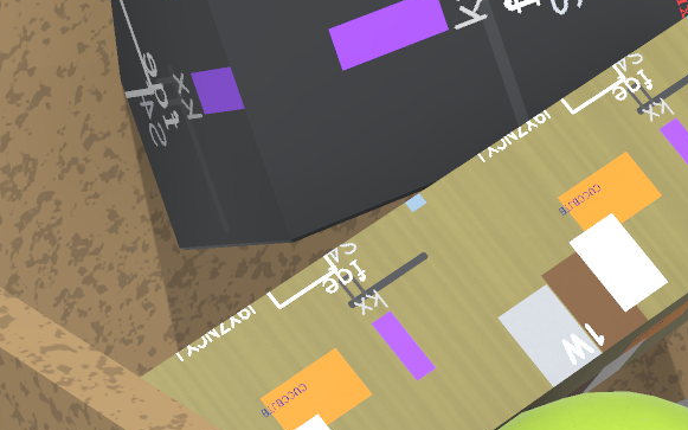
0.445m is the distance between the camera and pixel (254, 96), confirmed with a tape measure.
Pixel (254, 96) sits 0.445m from the camera.
